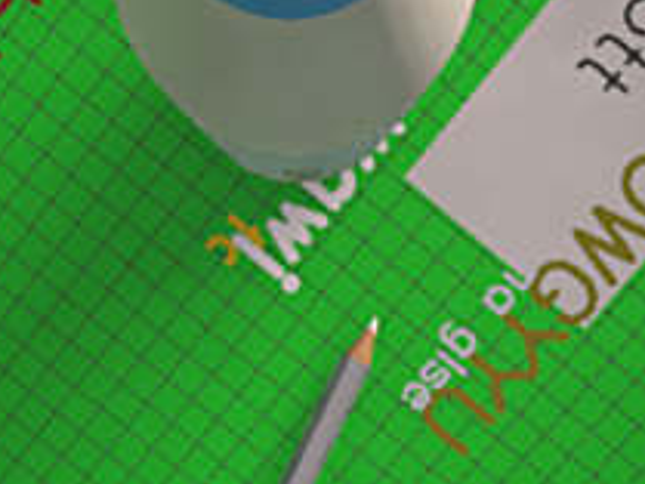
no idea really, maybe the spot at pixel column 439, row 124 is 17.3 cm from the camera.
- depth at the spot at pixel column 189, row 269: 23.4 cm
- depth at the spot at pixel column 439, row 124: 23.5 cm
